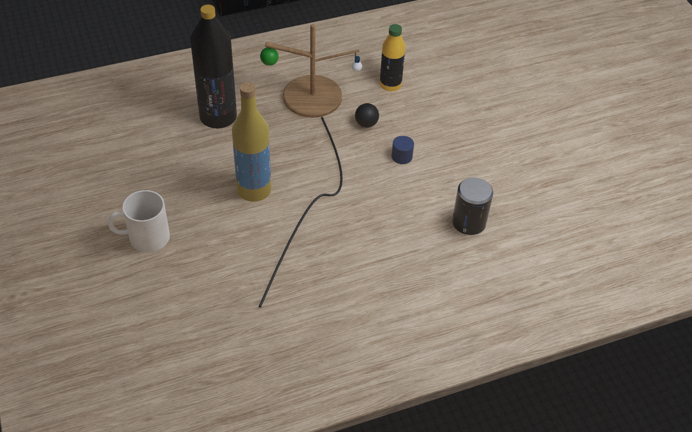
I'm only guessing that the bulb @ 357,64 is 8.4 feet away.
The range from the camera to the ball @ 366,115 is 7.2 feet.
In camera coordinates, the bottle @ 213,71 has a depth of 6.9 feet.
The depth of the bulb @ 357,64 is 7.3 feet.
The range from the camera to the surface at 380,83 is 7.6 feet.
